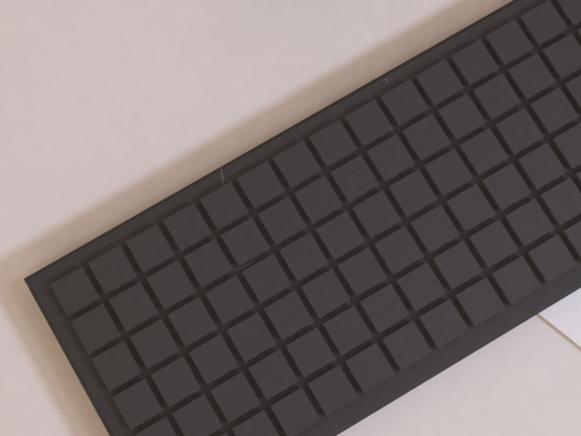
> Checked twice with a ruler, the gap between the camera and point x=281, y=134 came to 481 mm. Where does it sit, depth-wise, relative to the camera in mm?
481
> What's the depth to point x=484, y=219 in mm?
471
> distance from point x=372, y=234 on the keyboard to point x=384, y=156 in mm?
34
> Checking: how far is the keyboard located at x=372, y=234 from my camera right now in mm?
469
